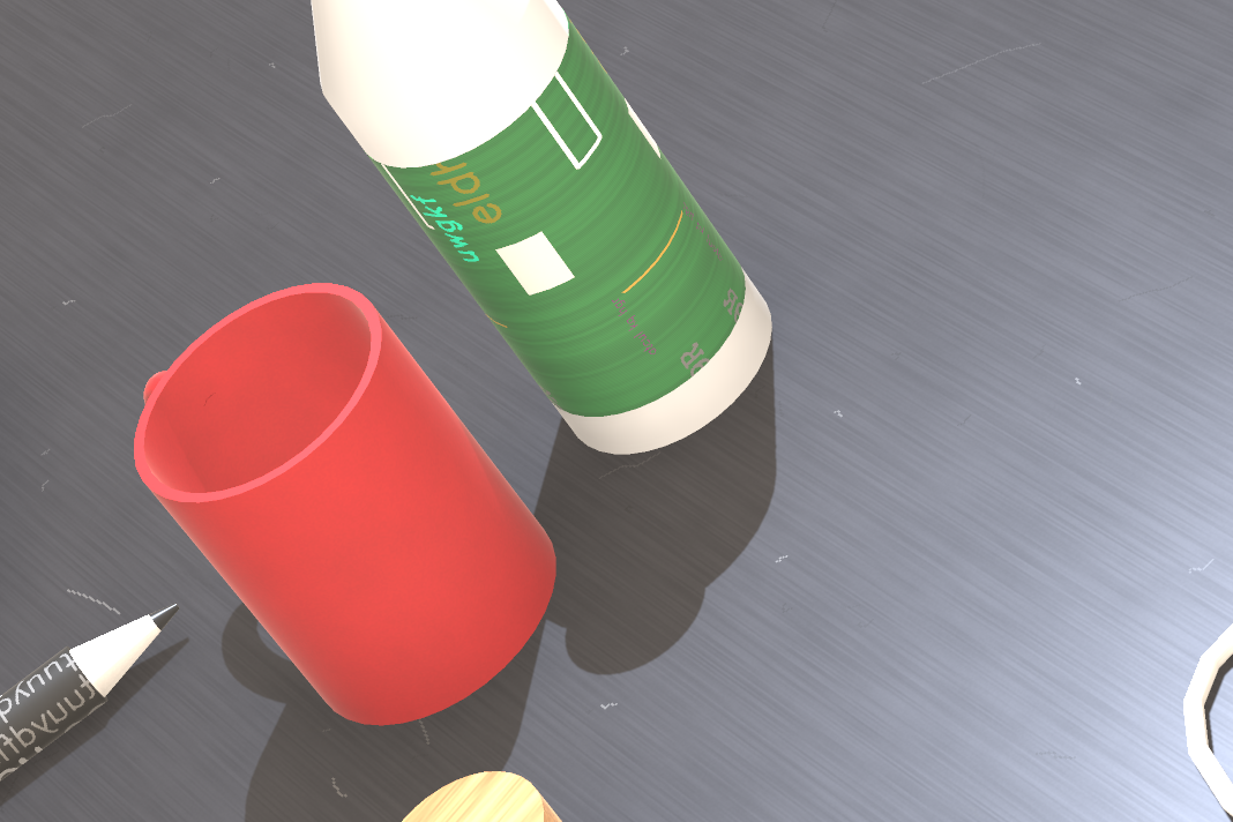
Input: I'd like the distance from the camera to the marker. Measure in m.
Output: 1.35 metres
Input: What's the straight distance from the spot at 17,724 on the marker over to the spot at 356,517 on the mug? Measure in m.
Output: 0.15 metres
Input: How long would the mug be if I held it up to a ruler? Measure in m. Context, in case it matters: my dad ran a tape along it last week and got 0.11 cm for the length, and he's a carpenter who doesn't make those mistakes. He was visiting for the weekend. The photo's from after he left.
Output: I think there's been a mix-up: it looks like 0.11 metres, not 0.11 cm.
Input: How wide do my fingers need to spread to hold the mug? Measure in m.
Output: 0.07 metres
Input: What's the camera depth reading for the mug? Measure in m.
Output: 1.25 metres
